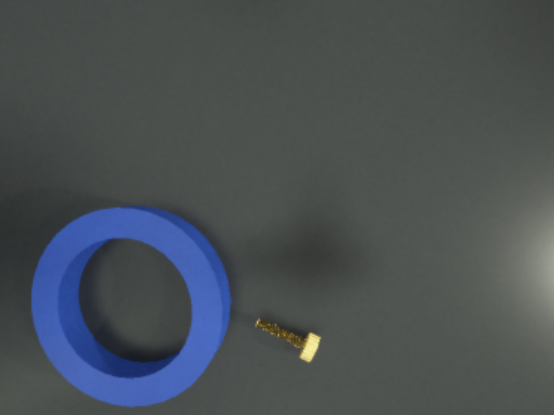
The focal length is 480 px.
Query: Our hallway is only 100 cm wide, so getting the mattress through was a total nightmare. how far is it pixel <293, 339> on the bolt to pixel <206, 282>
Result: 6 cm
